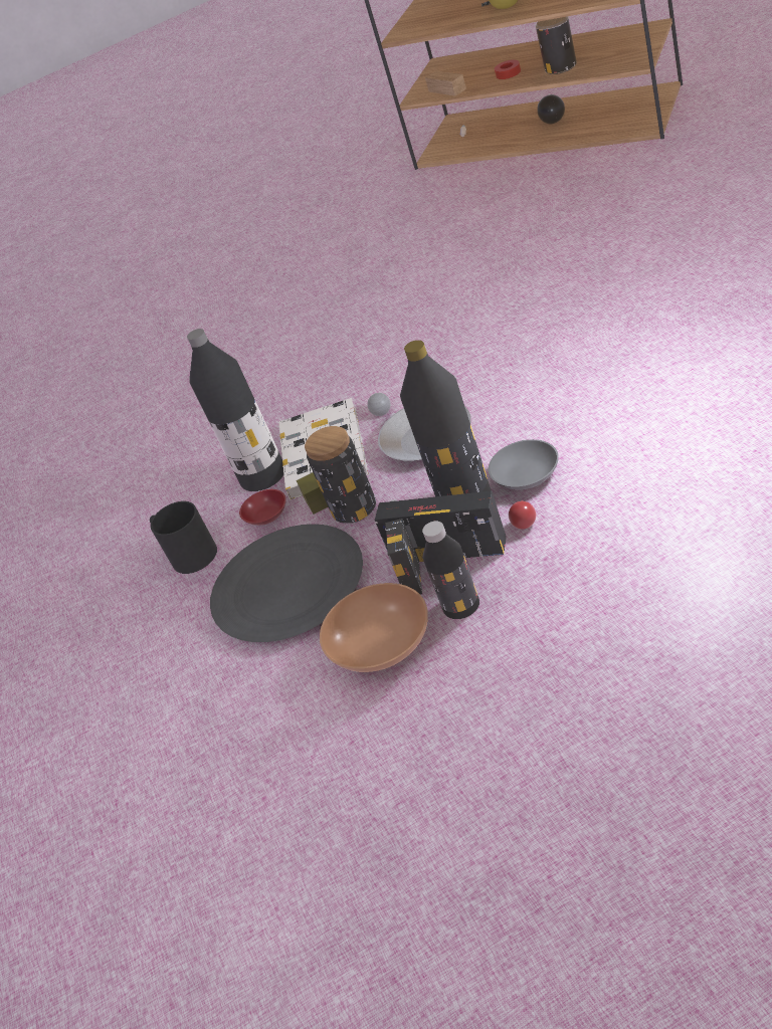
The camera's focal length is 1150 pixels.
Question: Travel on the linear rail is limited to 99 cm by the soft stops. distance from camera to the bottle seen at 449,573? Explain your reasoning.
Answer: True span ~ 5.4 cm
Endpoints: (430, 576), (466, 563)
Span in pixels = sqrt((466 - 430)**2 + (576 - 563)**2) = 38 px
Distance = focal length * true span / span in pixels = 1150 * 5.4 / 38 = 163.4 cm
